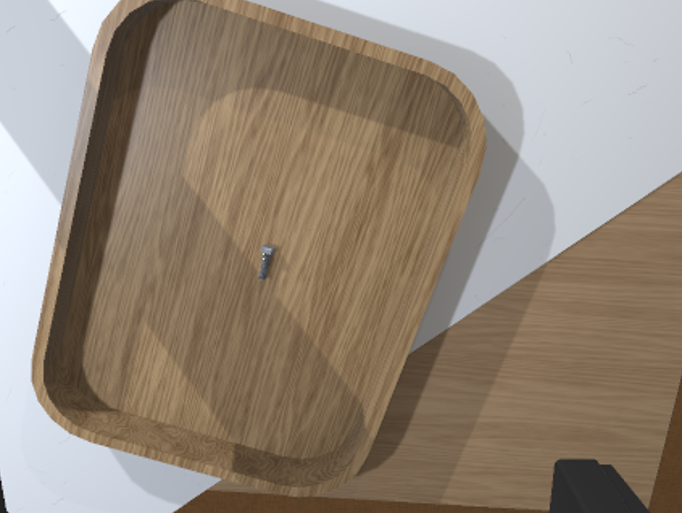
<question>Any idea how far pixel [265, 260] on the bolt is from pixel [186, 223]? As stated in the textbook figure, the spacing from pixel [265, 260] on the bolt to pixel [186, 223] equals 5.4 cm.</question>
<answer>The segment joining pixel [265, 260] on the bolt and pixel [186, 223] has a length of 5.4 cm.</answer>
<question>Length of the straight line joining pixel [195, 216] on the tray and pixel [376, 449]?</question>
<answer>In the real scene, pixel [195, 216] on the tray and pixel [376, 449] are separated by 20.4 cm, point to point.</answer>
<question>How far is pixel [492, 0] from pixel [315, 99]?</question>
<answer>Going straight from pixel [492, 0] to pixel [315, 99] covers 11.2 cm.</answer>
